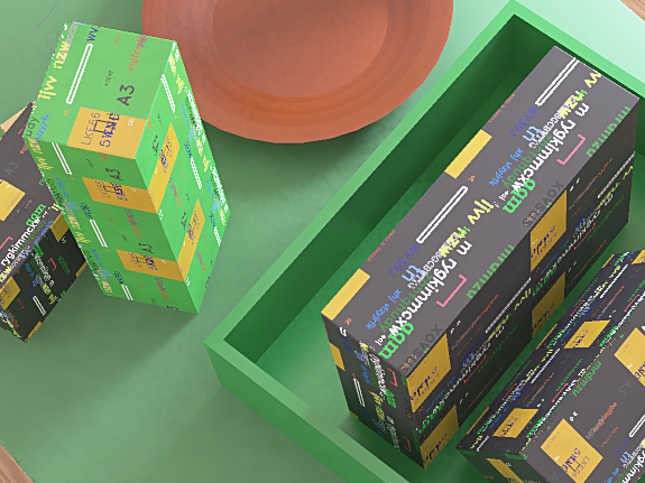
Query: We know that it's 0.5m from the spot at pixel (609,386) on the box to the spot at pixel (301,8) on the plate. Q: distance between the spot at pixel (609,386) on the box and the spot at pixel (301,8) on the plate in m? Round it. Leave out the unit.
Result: 0.5
